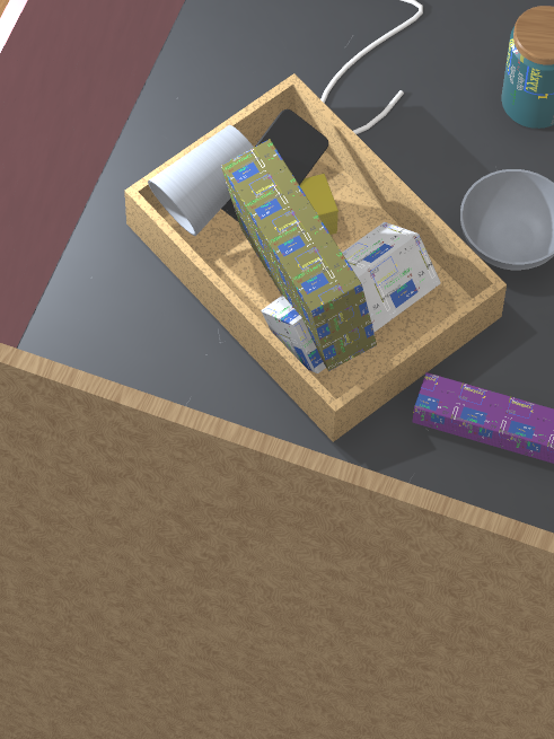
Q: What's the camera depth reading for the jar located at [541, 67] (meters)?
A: roughly 3.4 m
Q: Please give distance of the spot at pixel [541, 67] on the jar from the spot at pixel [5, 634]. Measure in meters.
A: roughly 0.93 m
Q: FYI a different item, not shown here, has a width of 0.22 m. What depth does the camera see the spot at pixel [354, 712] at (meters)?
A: roughly 3.25 m
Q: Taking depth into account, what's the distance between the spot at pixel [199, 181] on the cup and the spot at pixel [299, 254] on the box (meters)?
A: roughly 0.2 m
